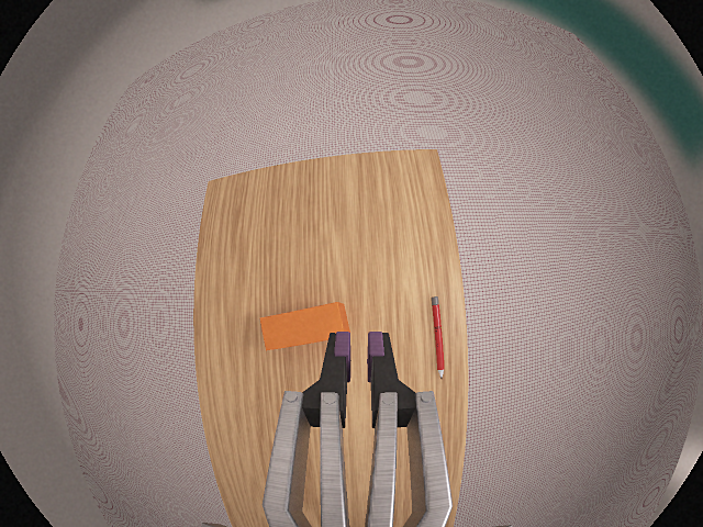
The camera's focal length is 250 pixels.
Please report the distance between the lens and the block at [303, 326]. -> approx. 32.9 centimetres
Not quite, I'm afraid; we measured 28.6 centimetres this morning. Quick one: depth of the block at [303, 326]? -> 28.6 centimetres
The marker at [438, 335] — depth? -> approx. 30.8 centimetres
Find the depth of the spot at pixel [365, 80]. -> approx. 140.6 centimetres
